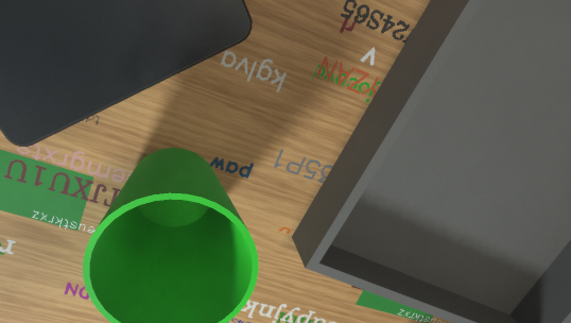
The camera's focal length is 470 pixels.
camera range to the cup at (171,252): 27.9 cm
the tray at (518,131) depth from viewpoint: 32.9 cm
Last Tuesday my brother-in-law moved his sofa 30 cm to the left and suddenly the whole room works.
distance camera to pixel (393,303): 36.6 cm
